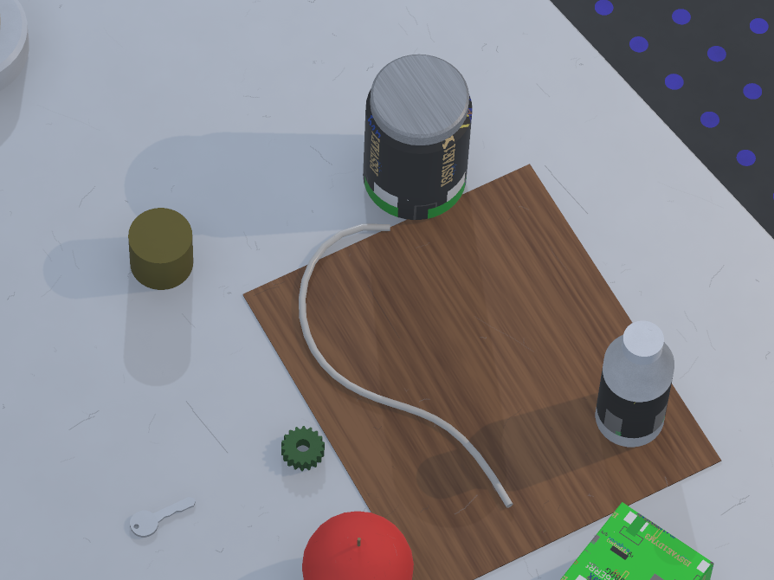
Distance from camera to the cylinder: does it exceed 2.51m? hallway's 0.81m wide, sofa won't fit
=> yes
